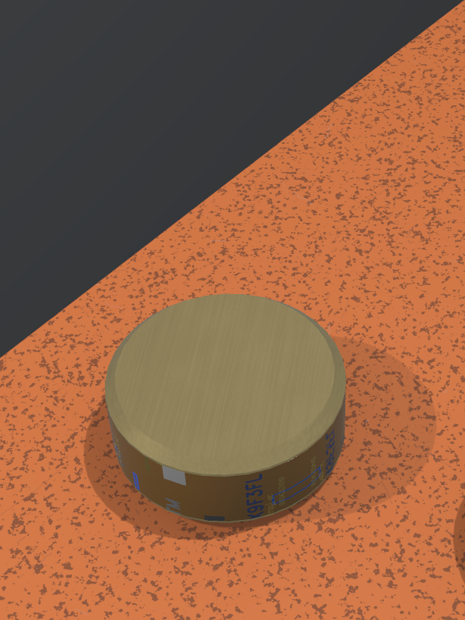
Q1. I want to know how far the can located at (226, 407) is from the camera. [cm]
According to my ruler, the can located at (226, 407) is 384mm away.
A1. 38.4 centimeters

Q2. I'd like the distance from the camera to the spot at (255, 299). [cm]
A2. around 41.6 centimeters

